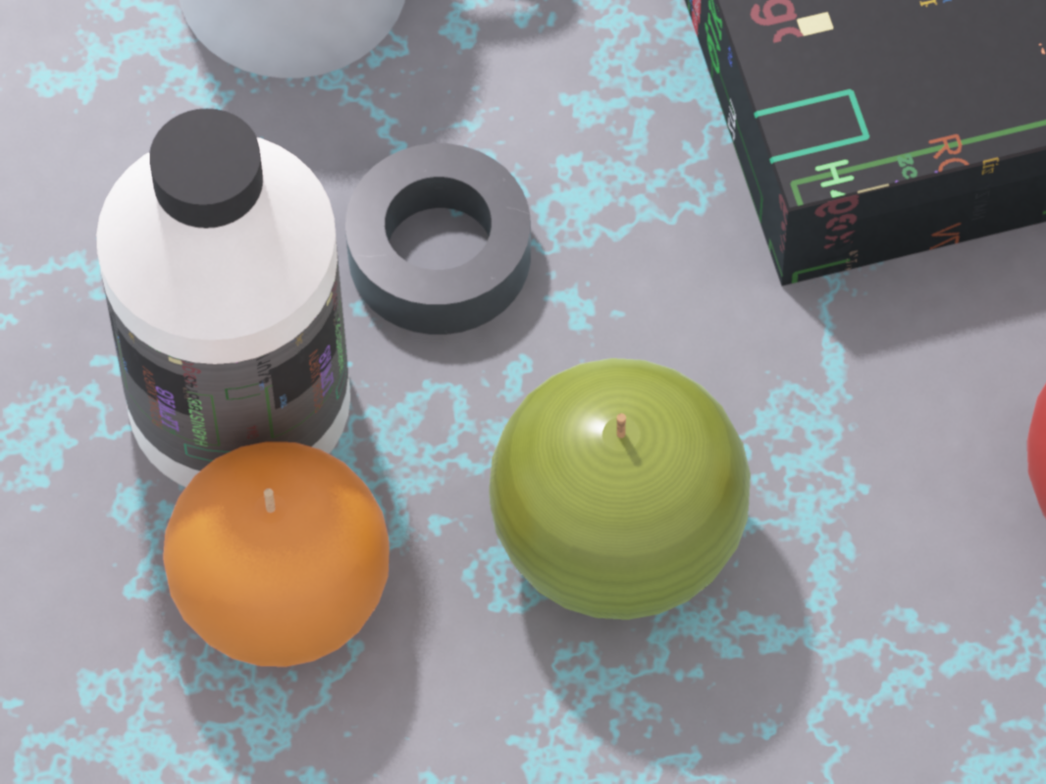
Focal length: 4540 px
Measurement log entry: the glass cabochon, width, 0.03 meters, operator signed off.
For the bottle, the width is 0.06 meters.
